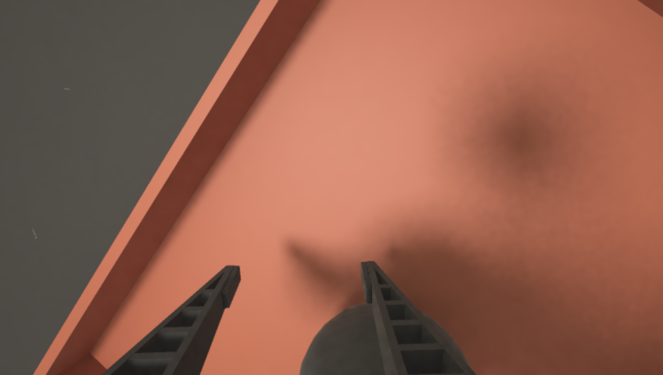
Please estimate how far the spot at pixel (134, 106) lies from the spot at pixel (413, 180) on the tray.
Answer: 15 cm
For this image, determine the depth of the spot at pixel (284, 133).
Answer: 17 cm
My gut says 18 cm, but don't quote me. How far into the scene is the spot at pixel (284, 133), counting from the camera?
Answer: 17 cm
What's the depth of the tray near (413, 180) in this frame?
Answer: 16 cm
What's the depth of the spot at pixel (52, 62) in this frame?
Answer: 20 cm
